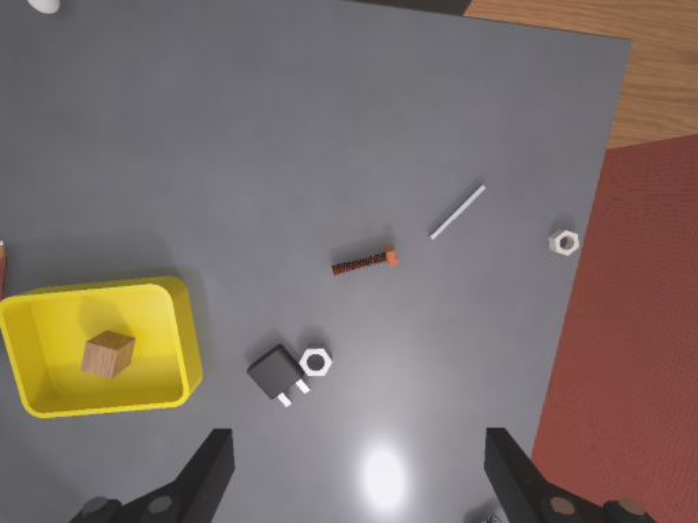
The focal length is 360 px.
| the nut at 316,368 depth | 12.9 in |
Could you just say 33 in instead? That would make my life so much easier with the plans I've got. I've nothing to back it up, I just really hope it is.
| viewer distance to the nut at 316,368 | 12.9 in |
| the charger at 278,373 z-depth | 12.8 in |
